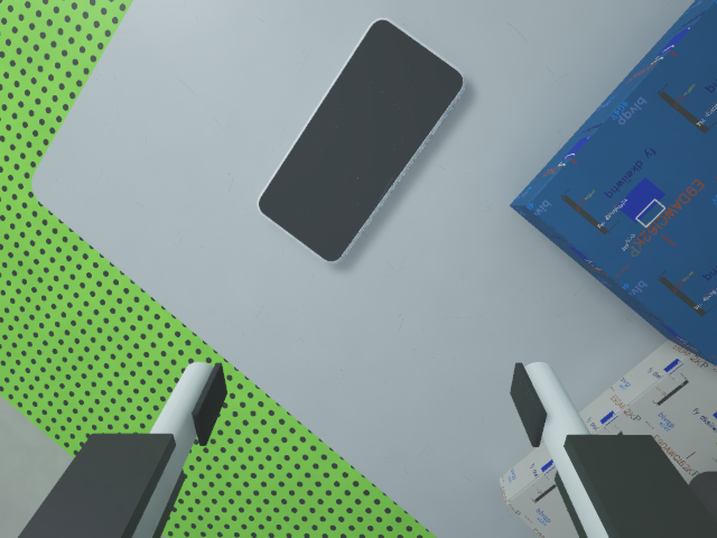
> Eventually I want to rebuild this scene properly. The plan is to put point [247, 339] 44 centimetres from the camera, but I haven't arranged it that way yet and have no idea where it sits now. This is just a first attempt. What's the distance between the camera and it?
34.5 centimetres
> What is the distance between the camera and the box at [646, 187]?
23.8 centimetres
